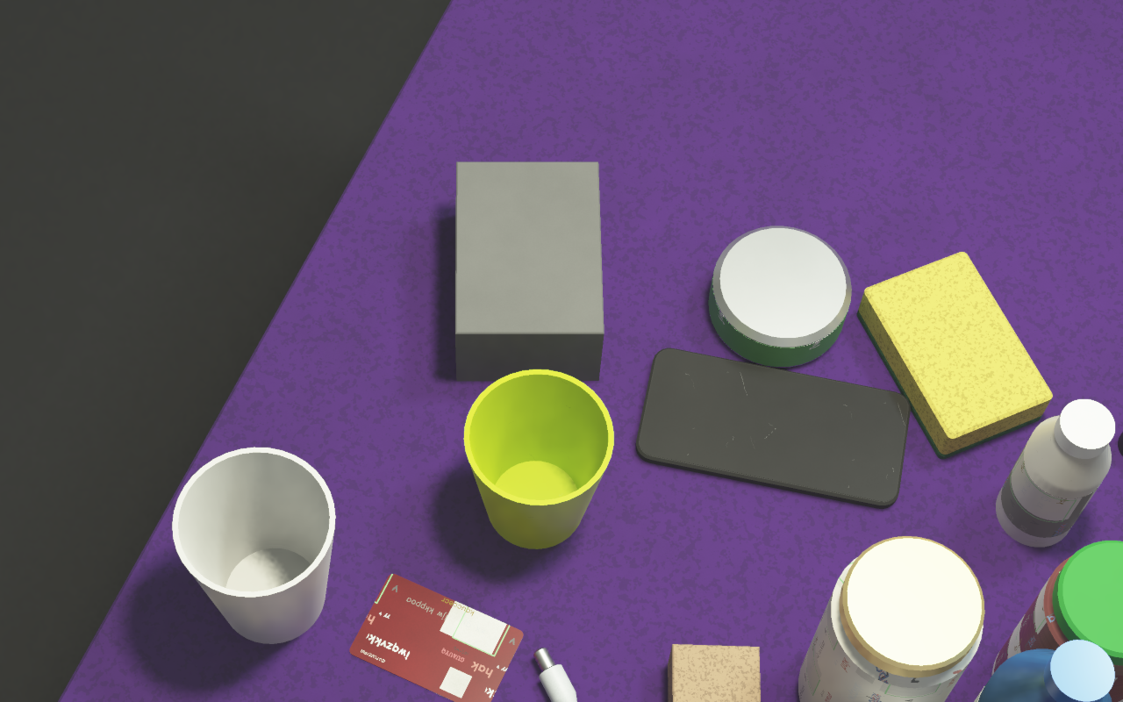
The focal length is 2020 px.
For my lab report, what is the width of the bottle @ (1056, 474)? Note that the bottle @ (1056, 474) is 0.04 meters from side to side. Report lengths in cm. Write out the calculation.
Real size ~ 4.0 cm (from the question)
So the width is 4.0 cm.
